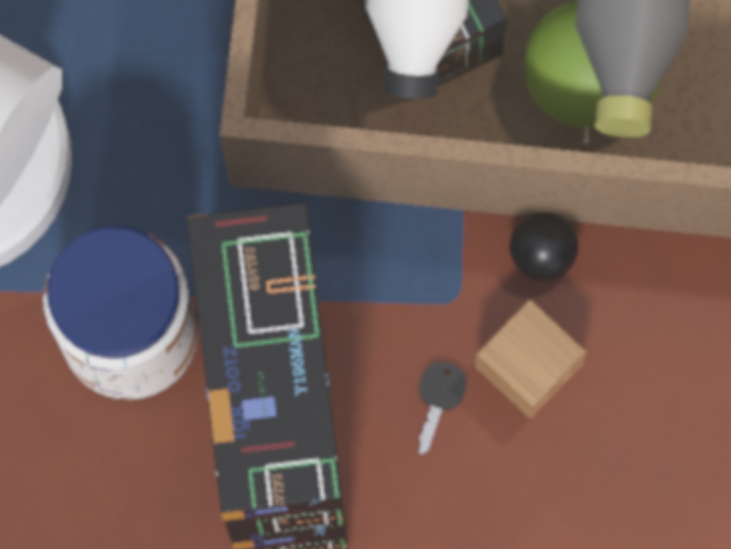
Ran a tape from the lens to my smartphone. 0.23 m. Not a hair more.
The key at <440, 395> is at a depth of 2.03 m.
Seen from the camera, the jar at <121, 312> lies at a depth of 1.91 m.
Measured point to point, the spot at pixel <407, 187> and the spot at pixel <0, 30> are 0.26 m apart.
